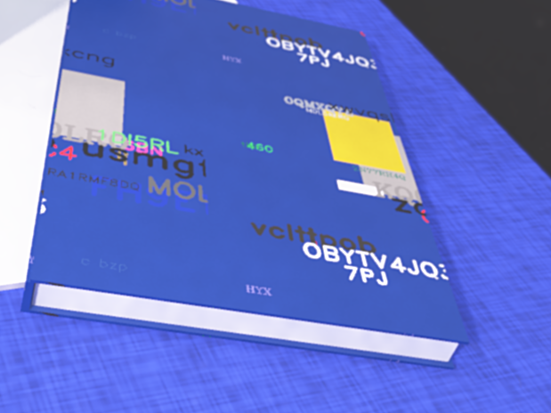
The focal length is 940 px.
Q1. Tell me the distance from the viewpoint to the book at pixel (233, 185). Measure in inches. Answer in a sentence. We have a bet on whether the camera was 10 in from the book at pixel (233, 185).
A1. Its depth is about 11.2 in.

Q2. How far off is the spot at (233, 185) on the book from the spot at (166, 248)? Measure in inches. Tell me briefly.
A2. Close to 1.5 in.

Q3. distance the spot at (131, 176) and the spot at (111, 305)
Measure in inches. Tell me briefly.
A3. Roughly 1.8 in.

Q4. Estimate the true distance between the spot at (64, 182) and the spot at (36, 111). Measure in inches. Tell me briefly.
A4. Somewhere around 2 in.

